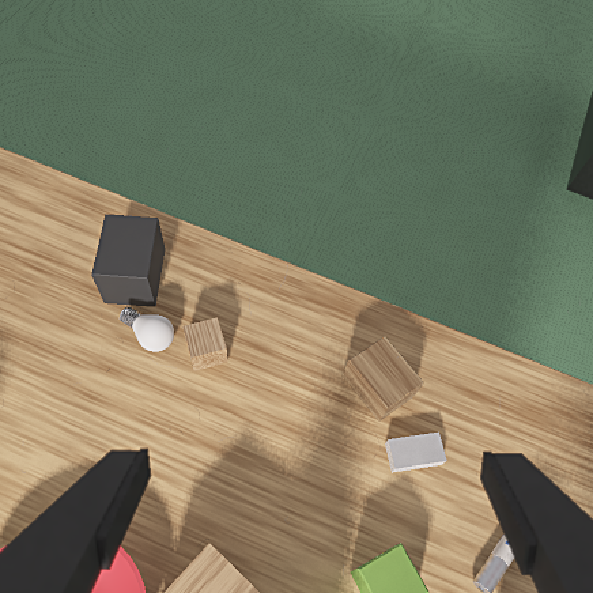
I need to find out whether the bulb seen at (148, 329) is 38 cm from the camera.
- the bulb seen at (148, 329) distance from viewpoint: 46.2 cm.
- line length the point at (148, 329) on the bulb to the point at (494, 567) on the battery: 30.8 cm.
